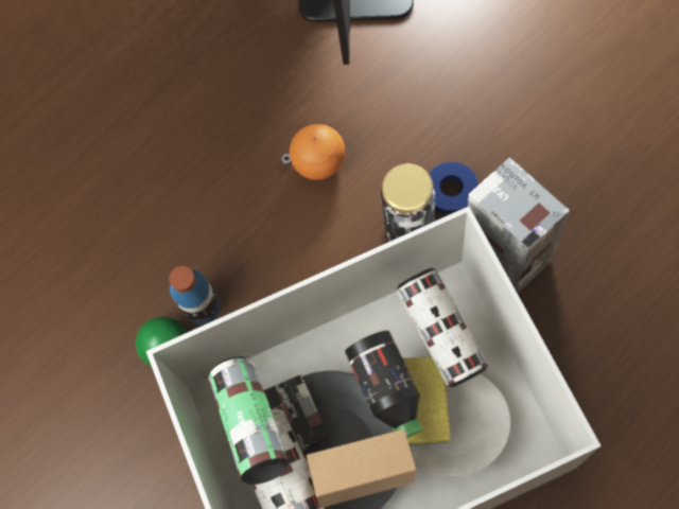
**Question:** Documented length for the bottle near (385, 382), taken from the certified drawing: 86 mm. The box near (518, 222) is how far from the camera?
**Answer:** About 756 mm

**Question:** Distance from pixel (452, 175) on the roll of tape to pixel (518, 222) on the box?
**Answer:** About 152 mm

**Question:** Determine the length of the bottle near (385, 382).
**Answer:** 86 mm

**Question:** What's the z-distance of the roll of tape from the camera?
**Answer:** About 894 mm

